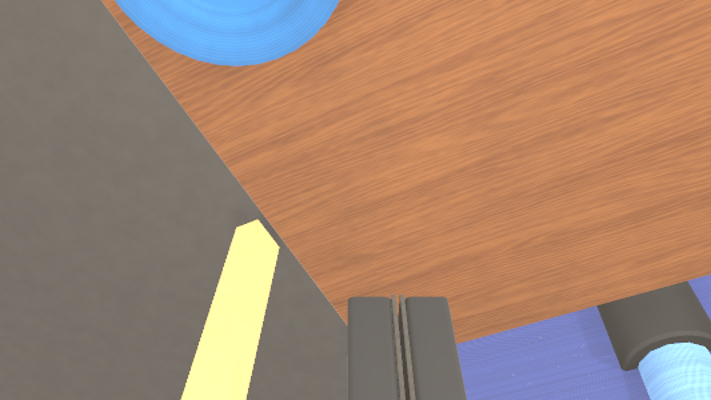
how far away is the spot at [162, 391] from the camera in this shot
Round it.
88 inches.
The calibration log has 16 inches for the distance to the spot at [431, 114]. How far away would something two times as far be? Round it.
32 inches.
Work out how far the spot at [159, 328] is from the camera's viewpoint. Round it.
81 inches.
